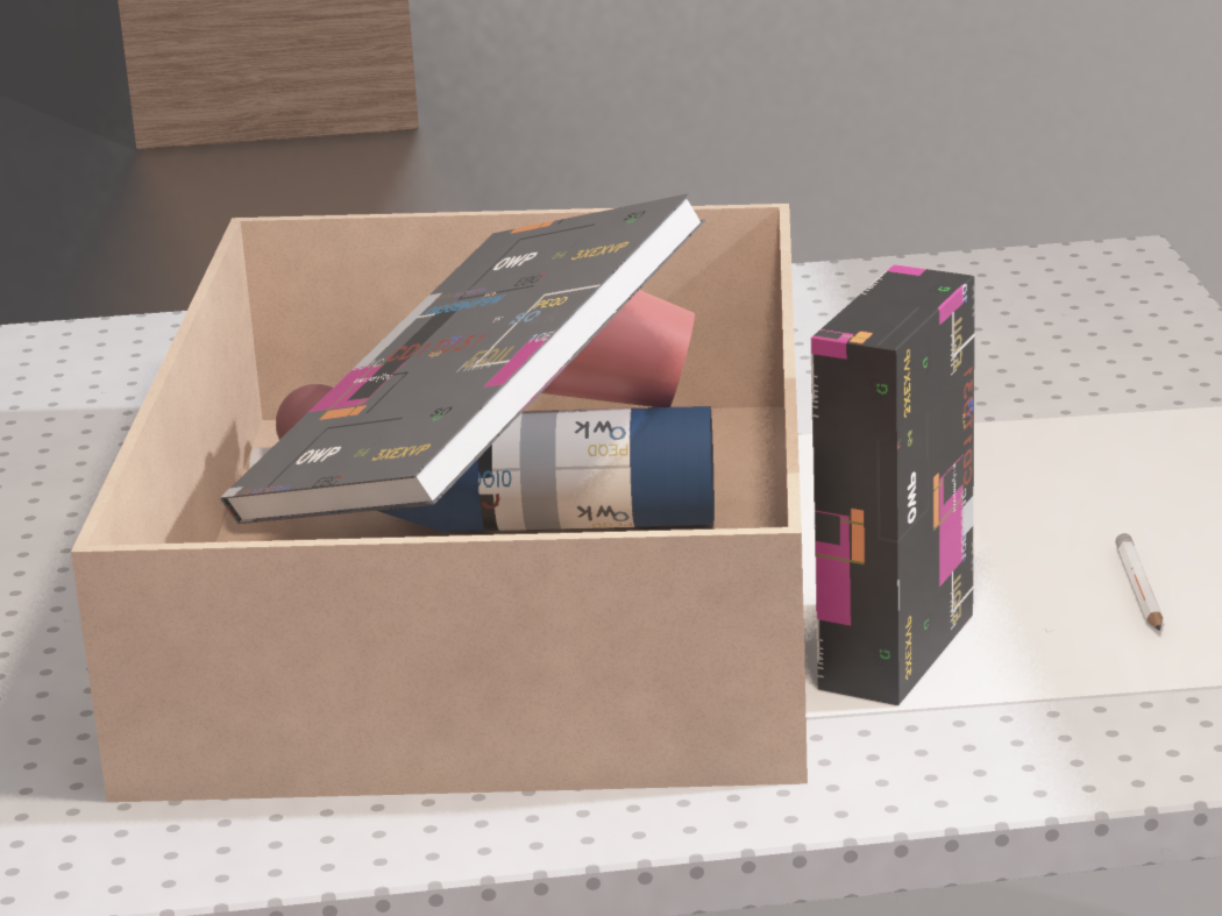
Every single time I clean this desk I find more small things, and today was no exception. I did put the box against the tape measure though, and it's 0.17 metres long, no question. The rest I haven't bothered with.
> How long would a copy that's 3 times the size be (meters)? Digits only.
0.51
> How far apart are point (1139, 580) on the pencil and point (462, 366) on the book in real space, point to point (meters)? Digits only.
0.29
